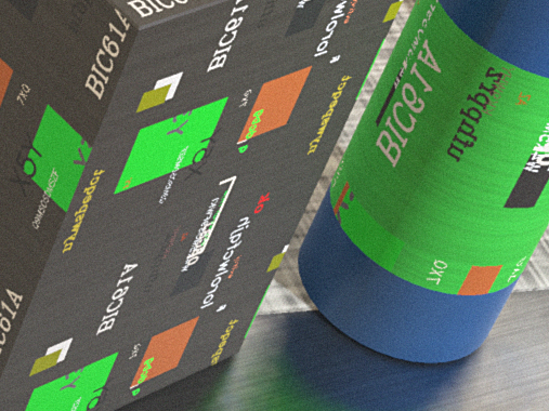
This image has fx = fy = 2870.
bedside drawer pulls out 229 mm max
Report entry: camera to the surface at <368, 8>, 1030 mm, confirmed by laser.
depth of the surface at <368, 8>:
1030 mm
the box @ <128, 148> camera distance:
971 mm
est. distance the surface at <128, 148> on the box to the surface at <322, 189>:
294 mm
